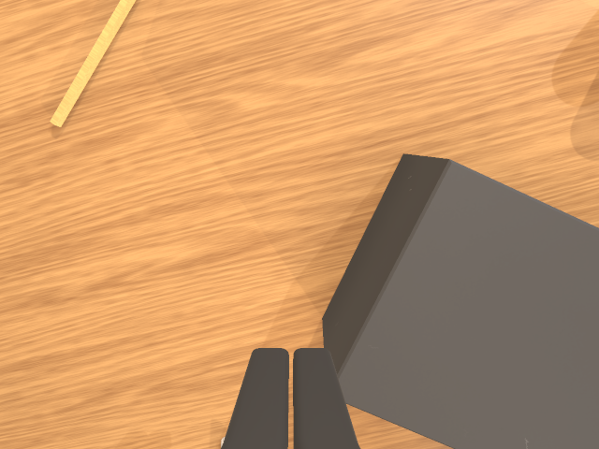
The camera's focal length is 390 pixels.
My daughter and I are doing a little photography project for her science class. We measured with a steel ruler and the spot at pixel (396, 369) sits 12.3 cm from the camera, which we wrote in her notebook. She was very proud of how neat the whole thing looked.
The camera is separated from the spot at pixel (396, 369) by 12.3 cm.
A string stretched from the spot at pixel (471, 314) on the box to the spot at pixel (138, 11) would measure 16.8 cm.
